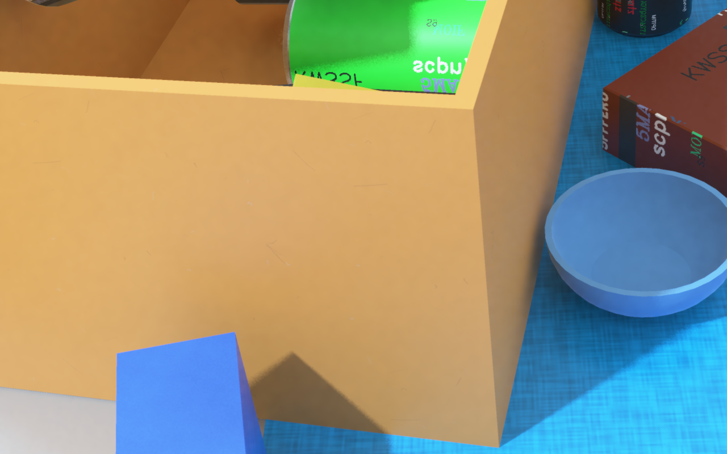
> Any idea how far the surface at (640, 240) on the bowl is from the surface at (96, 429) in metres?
roughly 0.26 m
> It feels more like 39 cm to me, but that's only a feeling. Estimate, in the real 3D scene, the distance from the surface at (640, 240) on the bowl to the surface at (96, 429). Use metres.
roughly 0.26 m
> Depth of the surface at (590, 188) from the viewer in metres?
roughly 0.598 m
